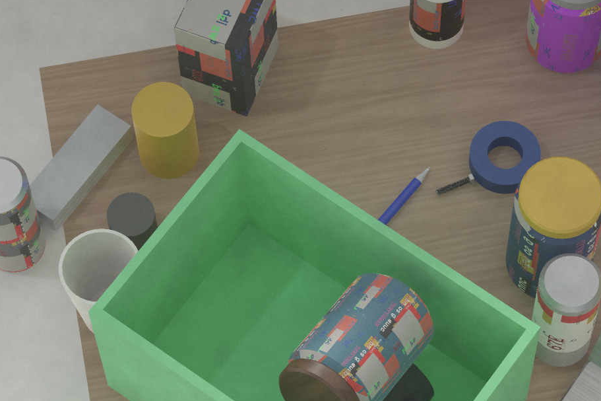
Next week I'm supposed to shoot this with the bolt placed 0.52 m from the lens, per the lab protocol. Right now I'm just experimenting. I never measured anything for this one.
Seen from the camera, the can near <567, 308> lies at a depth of 1.94 m.
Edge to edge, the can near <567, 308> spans 0.05 m.
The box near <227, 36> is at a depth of 2.05 m.
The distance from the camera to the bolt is 2.12 m.
